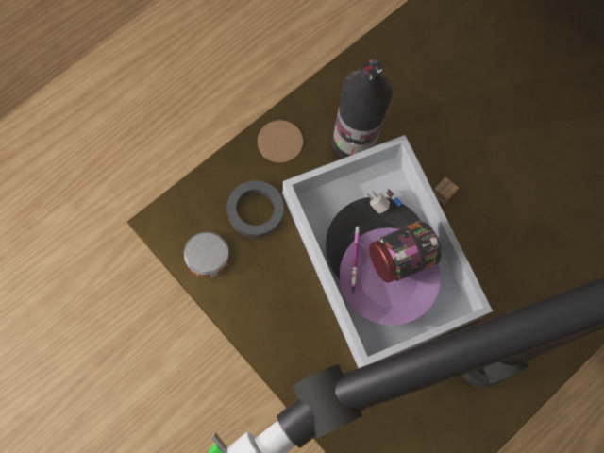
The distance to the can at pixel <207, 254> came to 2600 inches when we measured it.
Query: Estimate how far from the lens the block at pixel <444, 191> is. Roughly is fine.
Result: 57 inches.
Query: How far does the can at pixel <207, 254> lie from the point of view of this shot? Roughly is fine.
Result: 2600 inches can't be right. It looks like about 55 inches.
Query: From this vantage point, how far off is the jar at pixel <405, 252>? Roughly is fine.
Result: 51 inches.
